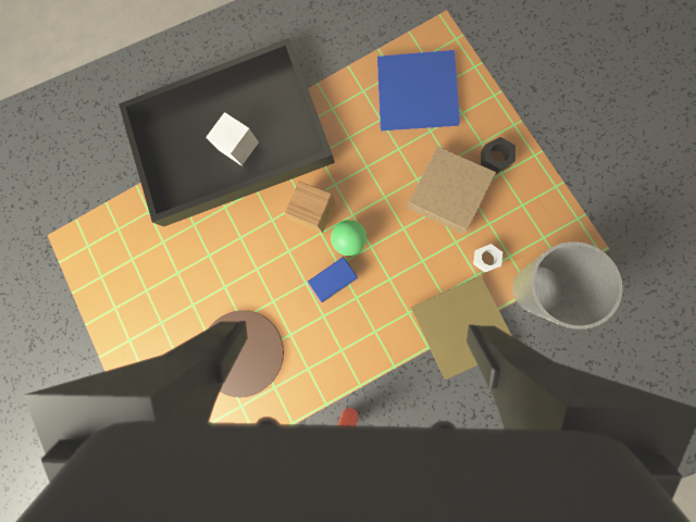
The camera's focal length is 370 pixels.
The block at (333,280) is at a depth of 40 cm.
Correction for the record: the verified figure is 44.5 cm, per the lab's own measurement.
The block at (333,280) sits 44.5 cm from the camera.
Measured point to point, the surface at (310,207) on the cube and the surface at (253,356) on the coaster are 19.6 cm apart.
